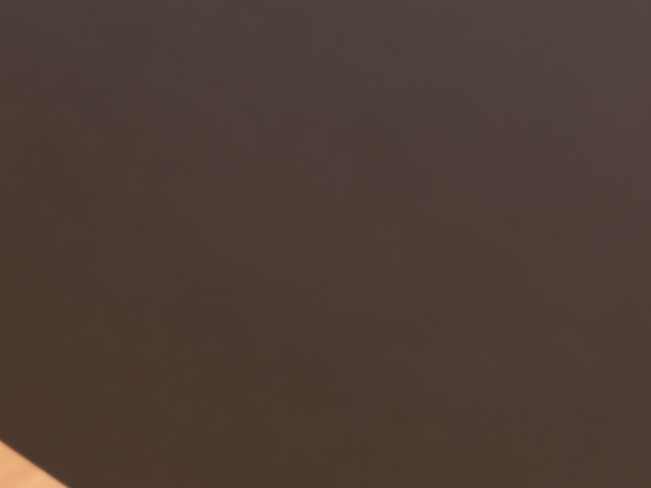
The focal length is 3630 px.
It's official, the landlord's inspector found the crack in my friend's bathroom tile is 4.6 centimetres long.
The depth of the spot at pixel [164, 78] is 58.5 centimetres.
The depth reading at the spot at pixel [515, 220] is 57.6 centimetres.
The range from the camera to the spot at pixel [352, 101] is 57.1 centimetres.
